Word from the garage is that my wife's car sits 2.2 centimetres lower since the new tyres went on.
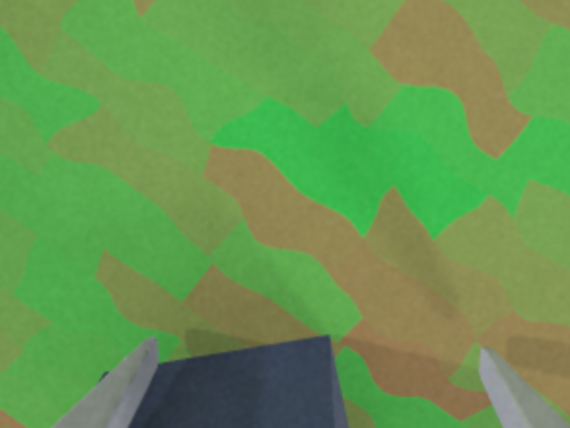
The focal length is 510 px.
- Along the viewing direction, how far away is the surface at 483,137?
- Approximately 9.9 centimetres.
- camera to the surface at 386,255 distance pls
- Approximately 10.9 centimetres.
